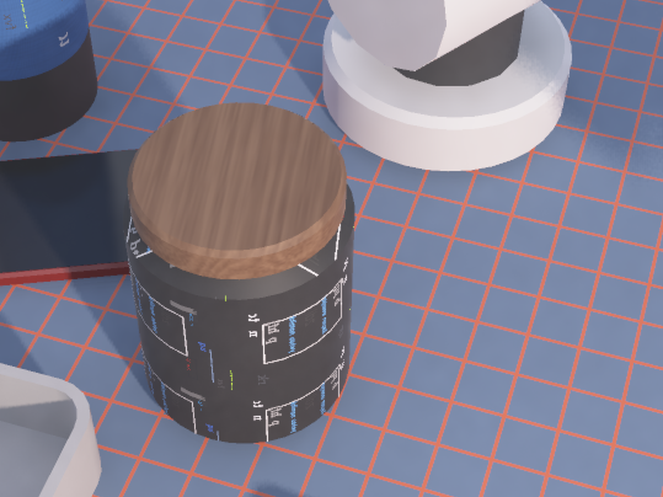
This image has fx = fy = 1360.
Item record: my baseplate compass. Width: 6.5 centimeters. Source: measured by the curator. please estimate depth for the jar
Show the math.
Physical size ≈ 8.4 cm
Endpoints: (130, 269), (352, 276)
Size in pixels = √((352 − 130)² + (276 − 269)²) = 222 px
Distance = focal length × physical size ÷ size in pixels = 1360 × 8.4 ÷ 222 = 51.5 cm
